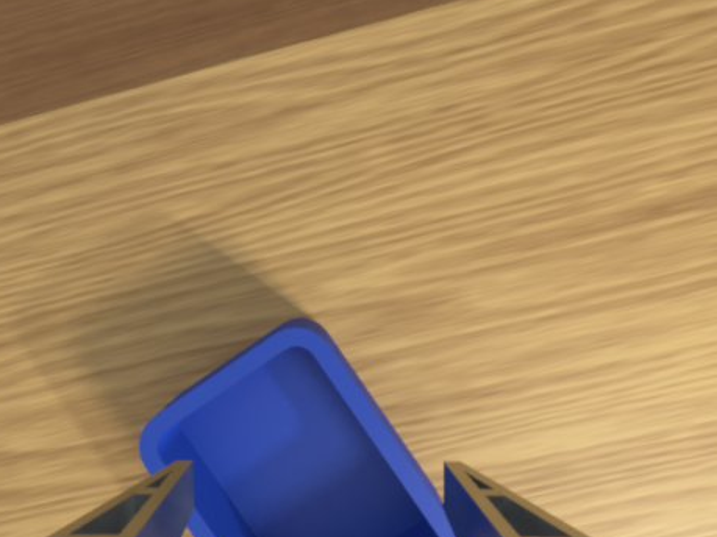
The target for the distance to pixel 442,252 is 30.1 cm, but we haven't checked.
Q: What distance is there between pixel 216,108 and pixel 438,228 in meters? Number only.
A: 0.126
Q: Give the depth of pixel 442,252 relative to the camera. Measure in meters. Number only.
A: 0.268
